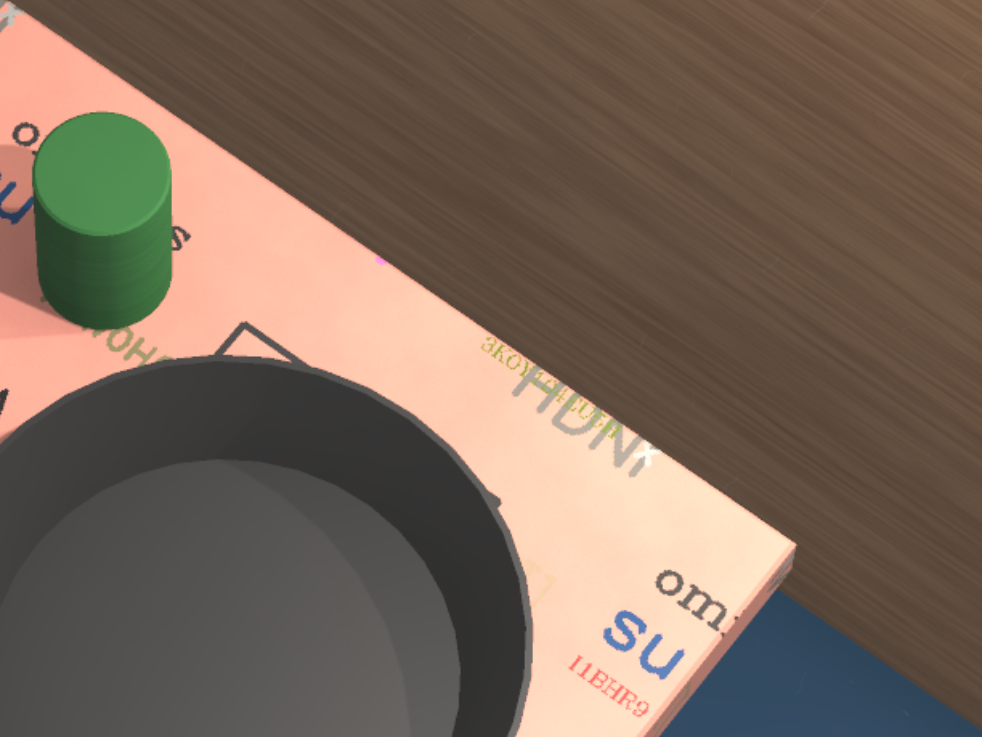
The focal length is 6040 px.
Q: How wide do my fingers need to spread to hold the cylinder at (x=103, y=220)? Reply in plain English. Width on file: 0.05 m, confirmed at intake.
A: It's 0.05 m, as stated.
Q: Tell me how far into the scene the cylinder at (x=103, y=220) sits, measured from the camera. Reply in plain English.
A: It's 2.23 m away.
